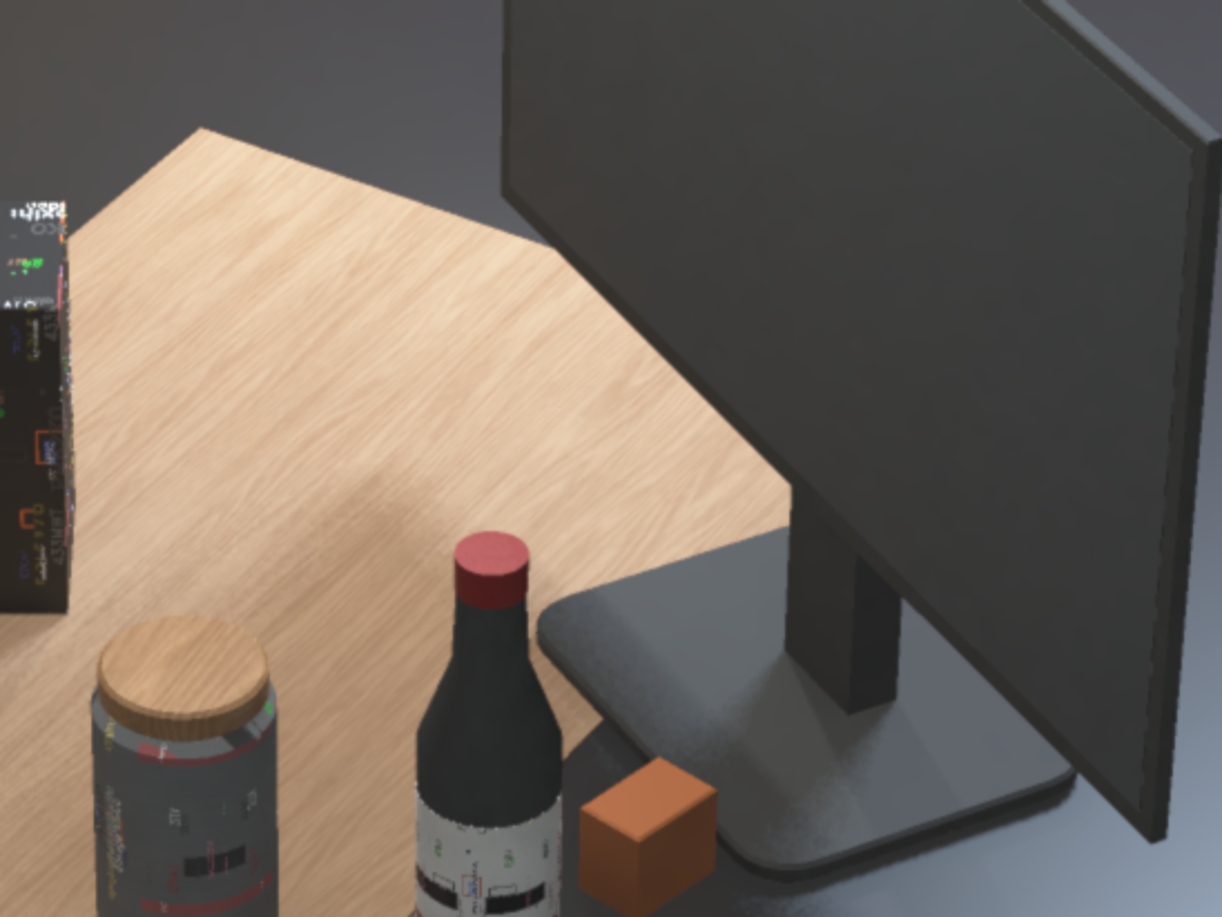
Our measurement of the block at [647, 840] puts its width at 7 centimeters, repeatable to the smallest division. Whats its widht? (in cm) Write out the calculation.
Physical span = 7.0 cm (your figure)
No estimate is needed, so the answer is 7.0 cm.
